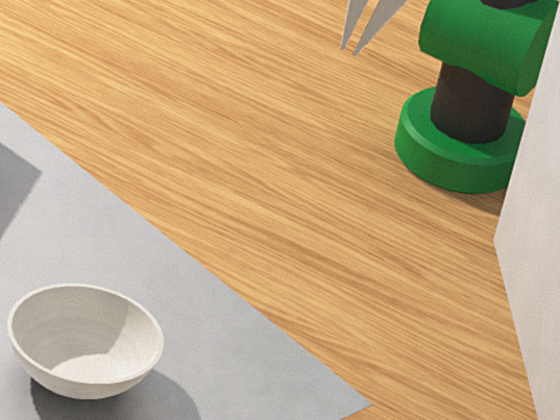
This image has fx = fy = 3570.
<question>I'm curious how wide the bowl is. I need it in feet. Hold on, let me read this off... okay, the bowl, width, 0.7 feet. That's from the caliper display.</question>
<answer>0.7 feet</answer>
